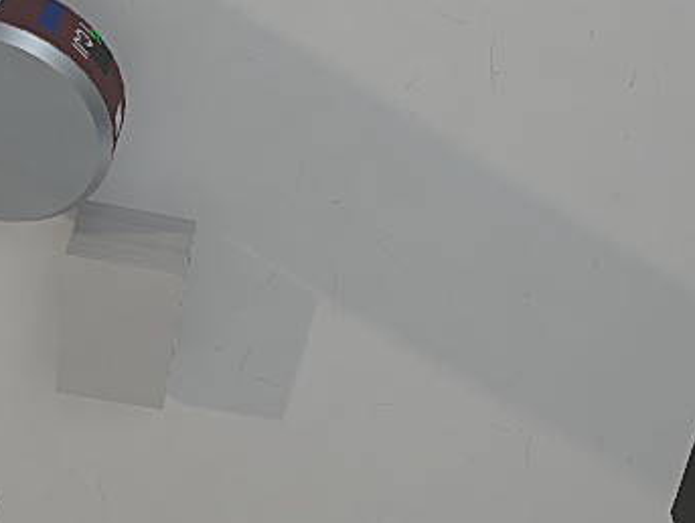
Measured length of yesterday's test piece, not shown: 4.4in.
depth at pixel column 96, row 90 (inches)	14.9
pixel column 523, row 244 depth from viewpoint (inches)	18.1
